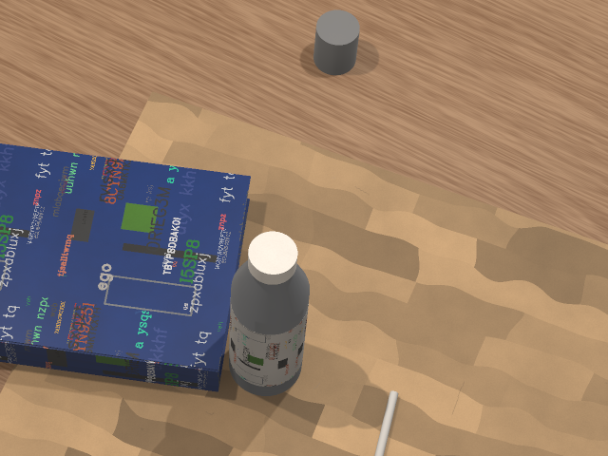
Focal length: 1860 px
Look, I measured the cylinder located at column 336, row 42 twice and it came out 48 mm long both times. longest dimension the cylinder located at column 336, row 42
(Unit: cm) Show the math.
Real size ≈ 4.8 cm (given)
No estimate is needed, so the answer is 4.8 cm.
